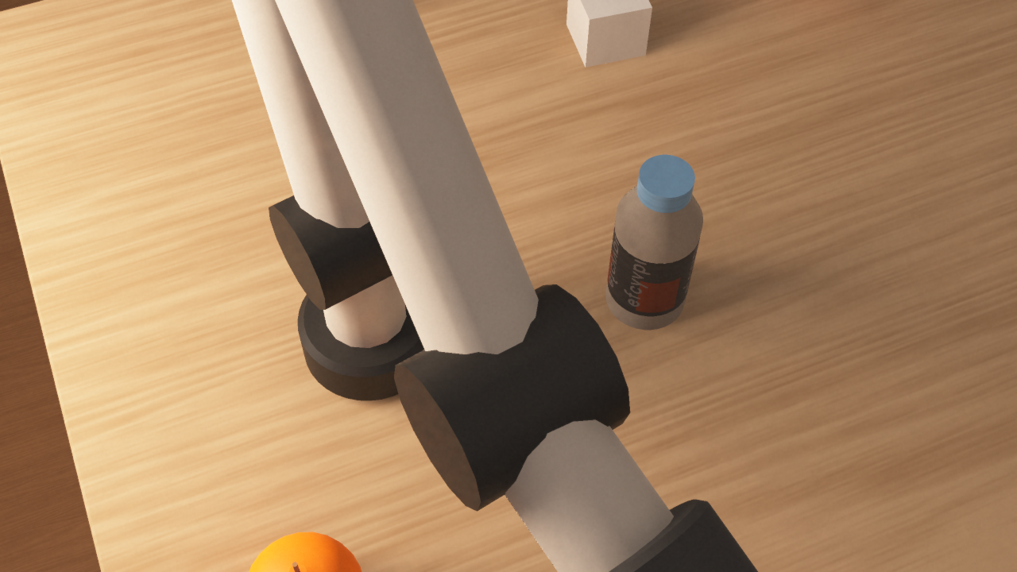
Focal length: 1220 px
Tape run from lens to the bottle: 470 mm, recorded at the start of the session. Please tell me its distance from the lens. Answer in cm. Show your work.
Distance ≈ 47.0 cm (as stated)
There's nothing to calculate: the depth is 47.0 cm.
